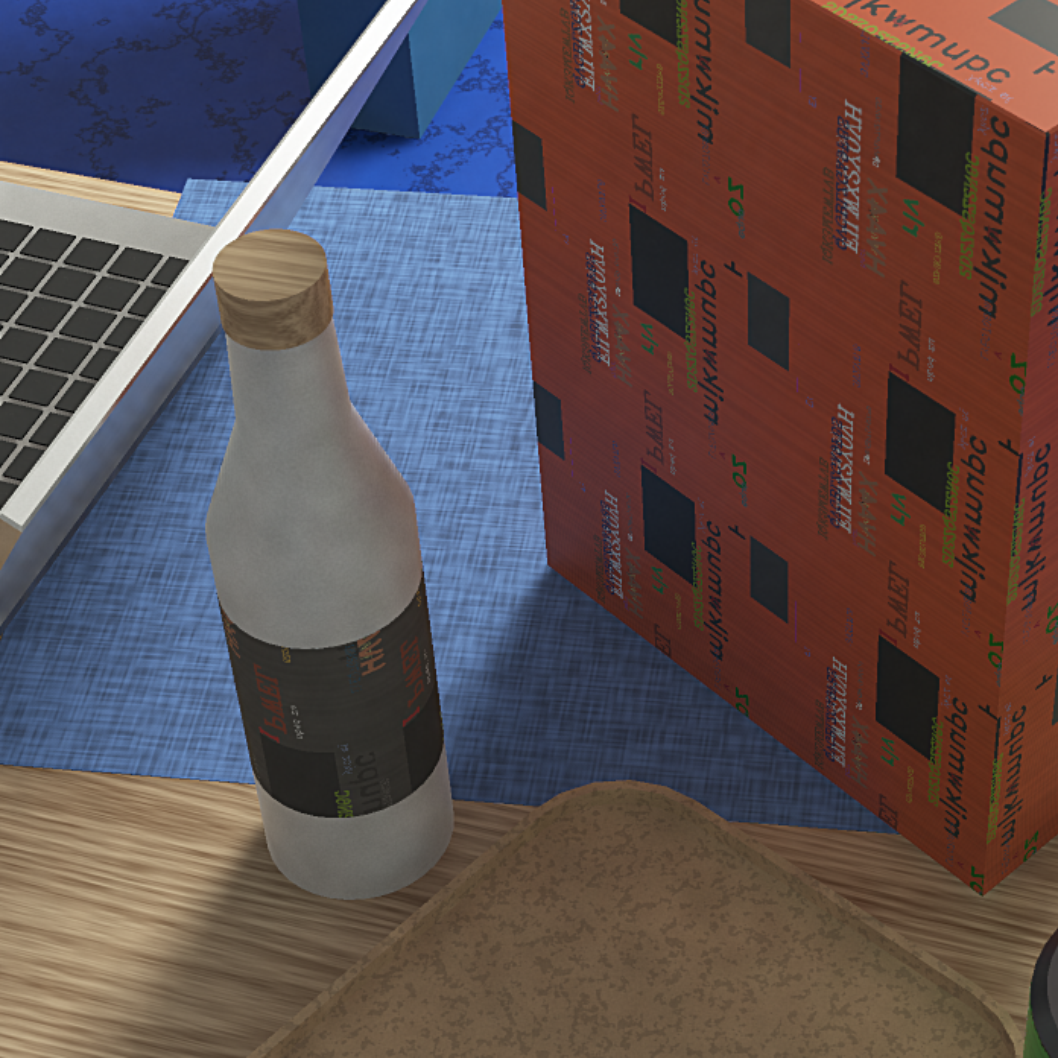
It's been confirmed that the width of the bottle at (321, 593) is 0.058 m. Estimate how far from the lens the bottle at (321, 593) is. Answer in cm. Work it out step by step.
True size = 5.8 cm (as stated)
Edge pixels: (215, 580), (418, 546)
Size in pixels = √((418 − 215)² + (580 − 546)²) = 206 px
Focal length ≈ 2790 px
Depth = focal length × true size ÷ size in pixels = 2790 × 5.8 ÷ 206 = 78.6 cm
